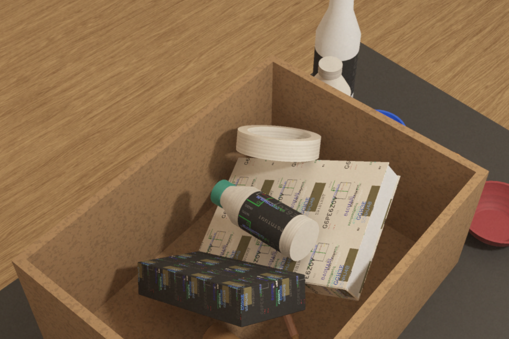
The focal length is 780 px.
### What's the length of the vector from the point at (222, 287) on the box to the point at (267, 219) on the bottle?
3.8 inches

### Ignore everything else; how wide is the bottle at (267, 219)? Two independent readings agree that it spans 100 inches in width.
I think there's been a mix-up: it looks like 1.8 inches, not 100 inches.

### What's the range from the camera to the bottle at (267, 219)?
32 inches

